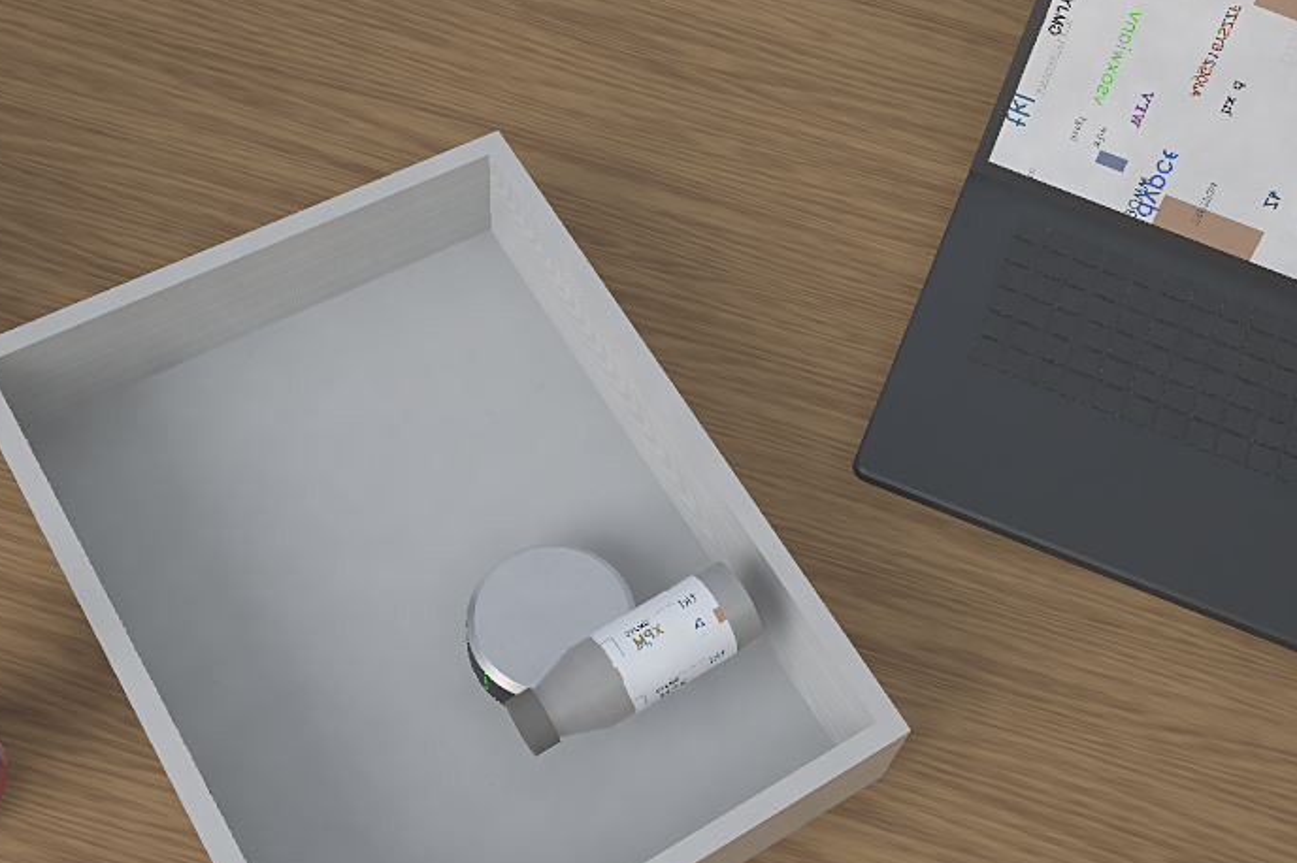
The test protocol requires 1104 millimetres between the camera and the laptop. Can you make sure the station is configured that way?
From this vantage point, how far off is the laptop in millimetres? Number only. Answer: 1037
